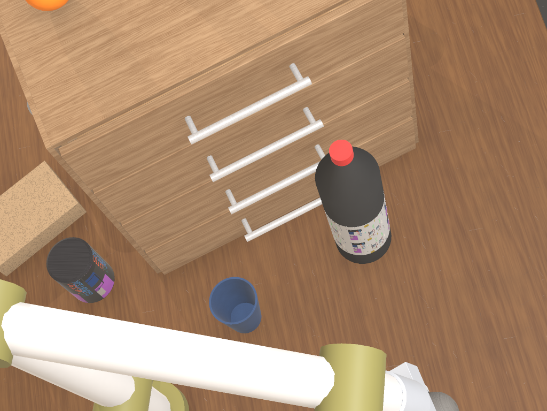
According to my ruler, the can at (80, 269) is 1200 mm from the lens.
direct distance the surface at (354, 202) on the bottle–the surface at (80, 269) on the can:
370 mm.
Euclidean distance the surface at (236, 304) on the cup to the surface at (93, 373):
301 mm.
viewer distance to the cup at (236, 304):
1236 mm.
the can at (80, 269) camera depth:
1200 mm.
